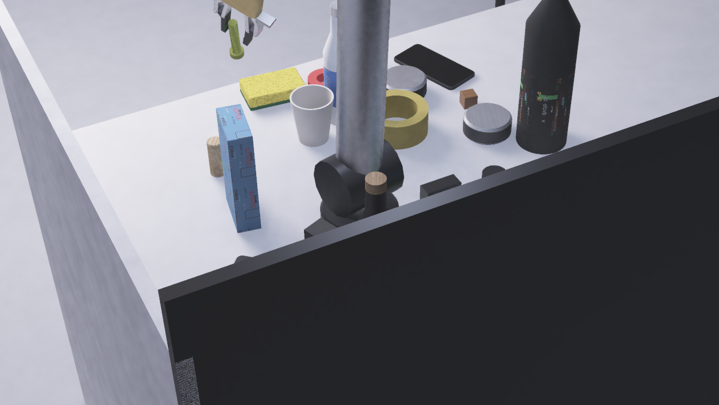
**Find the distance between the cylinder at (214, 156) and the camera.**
Approximately 6.4 ft

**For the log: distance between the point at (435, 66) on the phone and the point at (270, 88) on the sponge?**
Approximately 1 ft

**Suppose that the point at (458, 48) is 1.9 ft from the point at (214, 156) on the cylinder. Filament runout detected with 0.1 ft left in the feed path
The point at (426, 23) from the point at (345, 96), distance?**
Approximately 6.6 ft

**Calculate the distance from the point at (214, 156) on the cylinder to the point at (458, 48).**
1.9 ft

